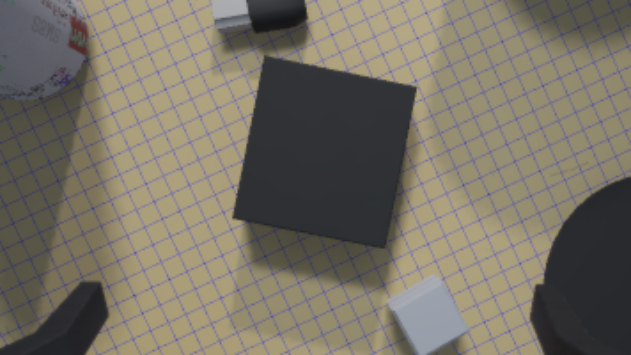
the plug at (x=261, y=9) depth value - 248 mm
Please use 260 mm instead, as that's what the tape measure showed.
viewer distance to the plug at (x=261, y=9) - 260 mm
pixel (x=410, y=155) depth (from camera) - 269 mm
